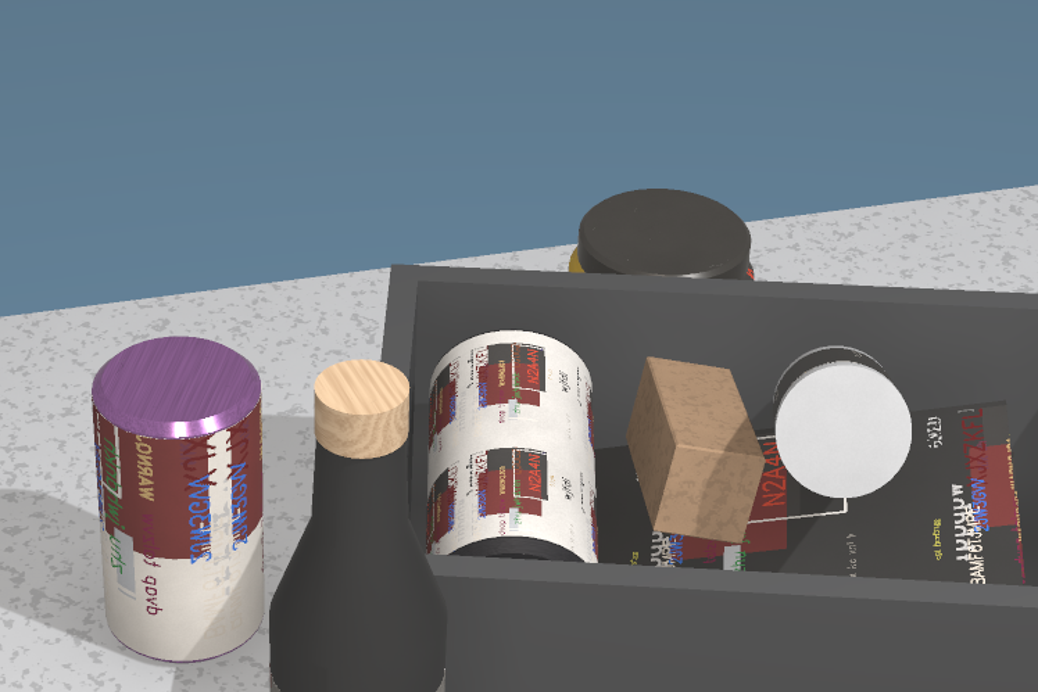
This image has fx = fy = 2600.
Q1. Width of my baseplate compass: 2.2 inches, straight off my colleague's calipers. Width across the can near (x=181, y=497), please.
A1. 2.5 inches

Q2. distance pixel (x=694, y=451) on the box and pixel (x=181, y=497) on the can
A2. Roughly 7.8 inches.

